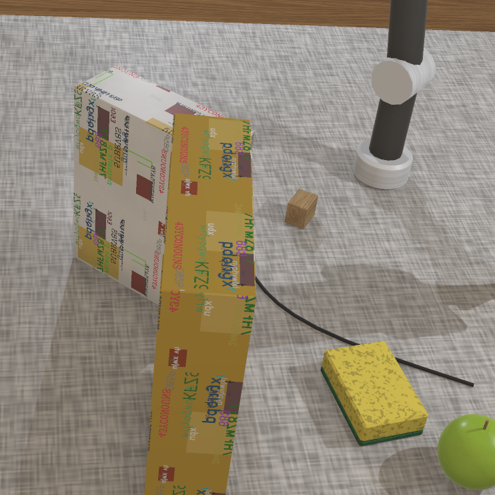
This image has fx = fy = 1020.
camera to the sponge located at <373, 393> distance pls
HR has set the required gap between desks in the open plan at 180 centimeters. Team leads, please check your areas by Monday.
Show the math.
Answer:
Physical size ≈ 9.9 cm
Edges: (350, 346), (398, 438)
Apparent size = √((398 - 350)² + (438 - 346)²) = 104 px
Depth = focal length · physical size / apparent size = 1020 · 9.9 / 104 = 97.1 cm
